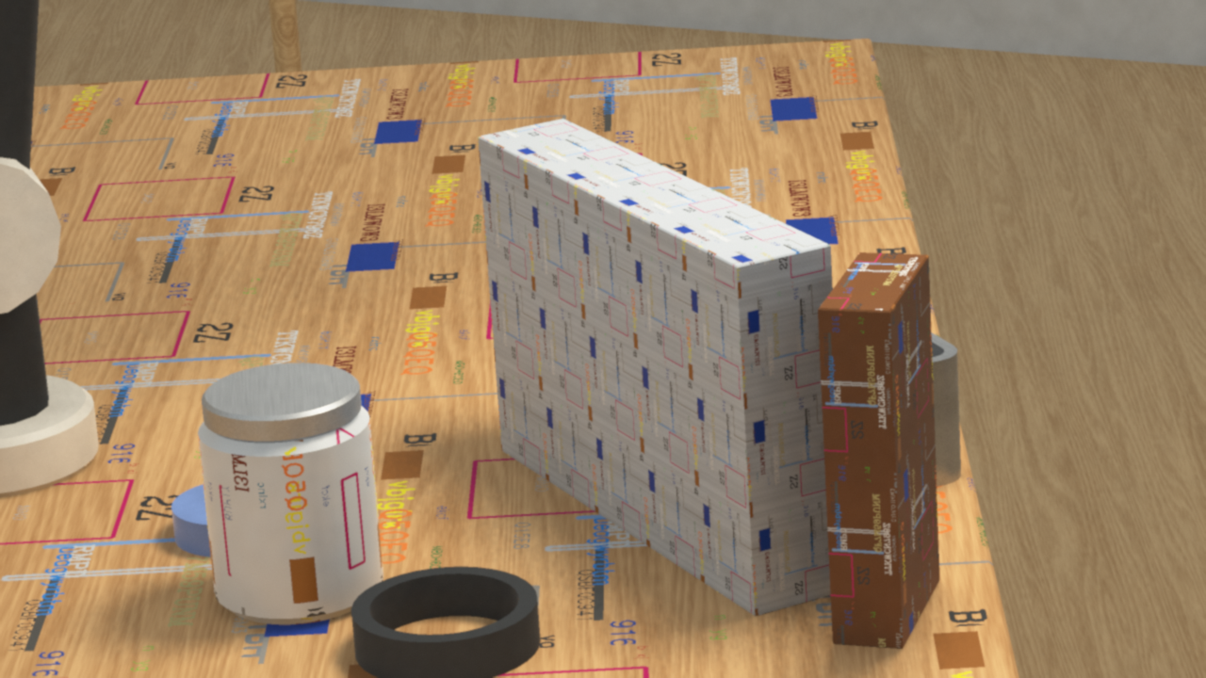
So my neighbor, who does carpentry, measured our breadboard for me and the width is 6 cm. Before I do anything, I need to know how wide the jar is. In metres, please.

The physical width of the jar comes out to 0.09 metres.

